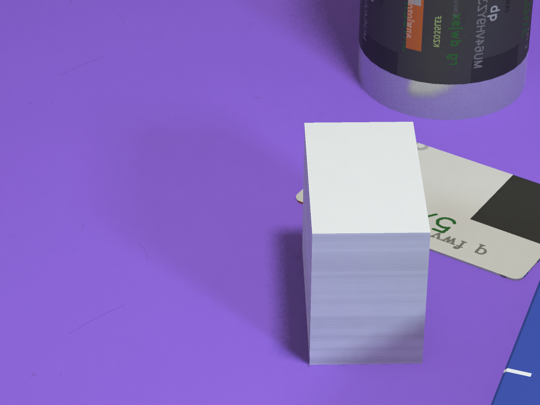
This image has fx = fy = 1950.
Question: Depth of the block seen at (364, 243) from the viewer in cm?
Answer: 56.6

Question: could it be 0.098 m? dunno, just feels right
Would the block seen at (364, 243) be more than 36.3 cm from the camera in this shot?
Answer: yes

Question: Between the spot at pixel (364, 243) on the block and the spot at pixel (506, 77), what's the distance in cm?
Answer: 16.2

